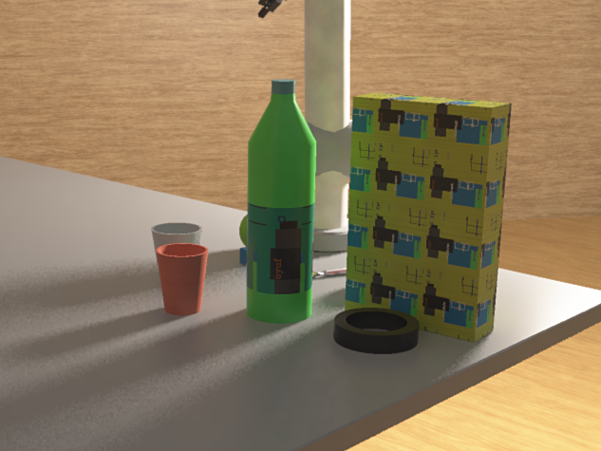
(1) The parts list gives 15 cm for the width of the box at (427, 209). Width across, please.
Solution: 15 cm
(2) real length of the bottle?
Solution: It's 24.2 cm long.
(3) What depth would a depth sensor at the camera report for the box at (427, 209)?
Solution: 94.7 cm from the camera.
